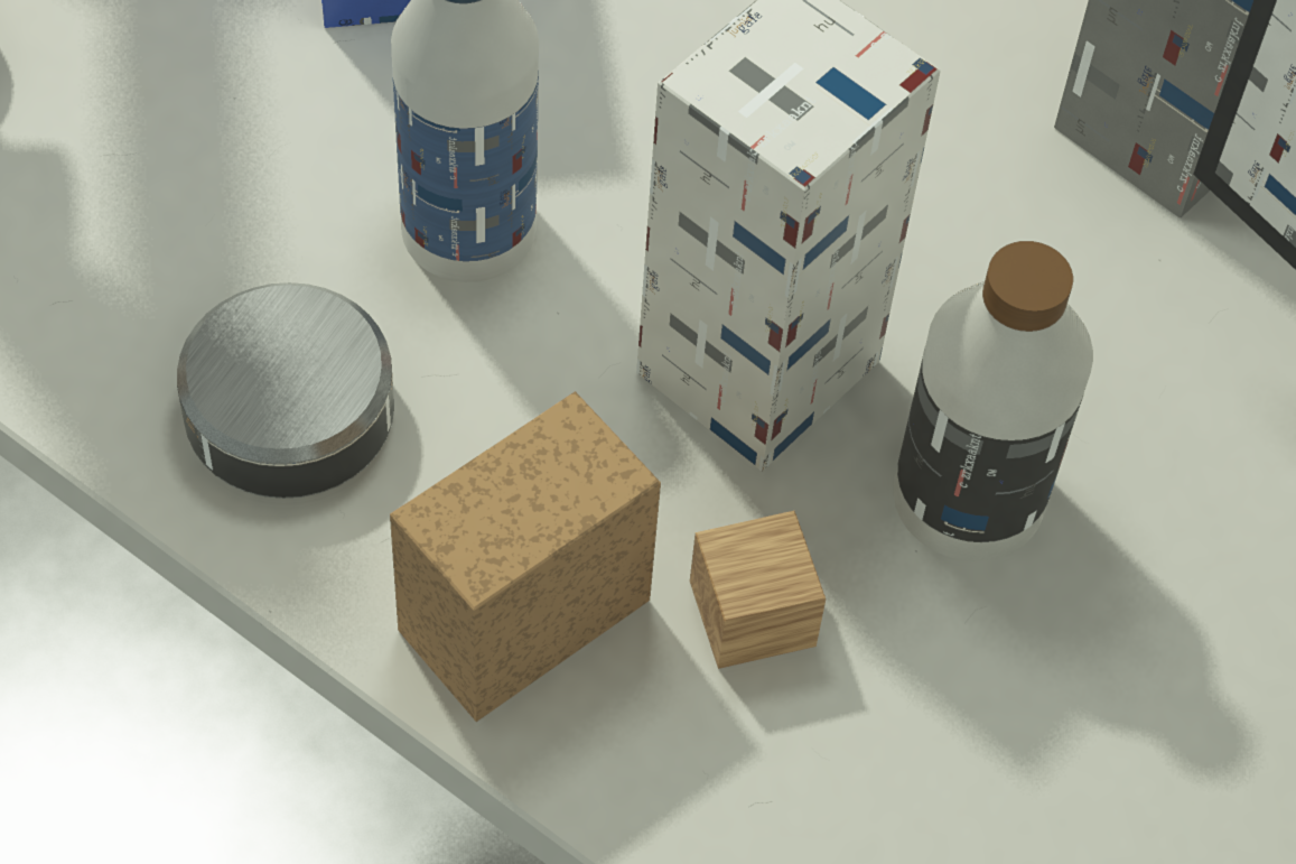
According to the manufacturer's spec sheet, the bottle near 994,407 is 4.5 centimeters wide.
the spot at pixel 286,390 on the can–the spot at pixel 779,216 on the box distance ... 17.1 centimeters
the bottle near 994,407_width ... 4.5 centimeters
